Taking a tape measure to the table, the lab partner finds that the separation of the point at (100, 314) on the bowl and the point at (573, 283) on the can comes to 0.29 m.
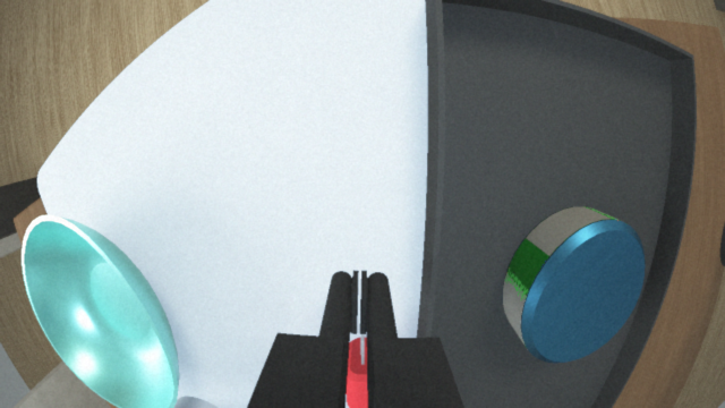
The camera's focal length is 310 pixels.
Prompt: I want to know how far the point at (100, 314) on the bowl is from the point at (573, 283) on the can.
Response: 0.29 m

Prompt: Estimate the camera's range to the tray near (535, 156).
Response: ~0.13 m

